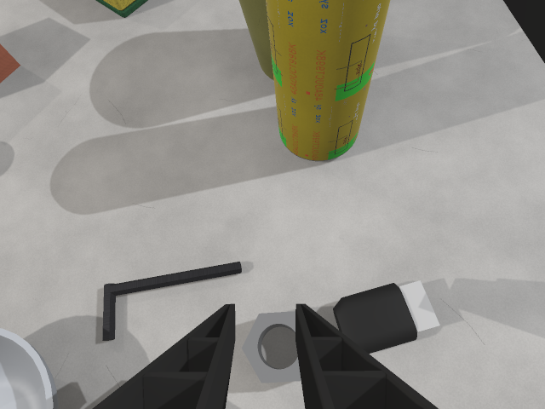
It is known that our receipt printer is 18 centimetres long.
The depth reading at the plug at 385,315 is 18.2 centimetres.
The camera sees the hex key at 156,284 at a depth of 20.6 centimetres.
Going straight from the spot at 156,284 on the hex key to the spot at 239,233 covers 5.6 centimetres.
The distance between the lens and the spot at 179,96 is 26.8 centimetres.
